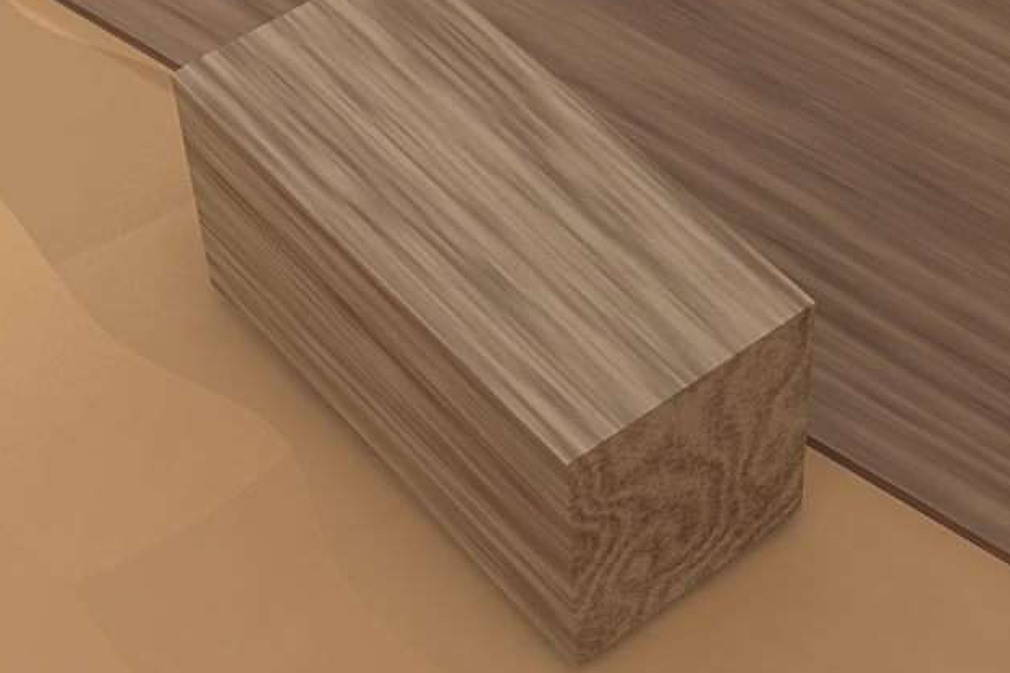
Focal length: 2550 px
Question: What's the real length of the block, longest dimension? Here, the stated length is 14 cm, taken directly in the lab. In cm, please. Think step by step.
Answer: True size ≈ 14.0 cm (given)
There's nothing to calculate: the length is 14.0 cm.
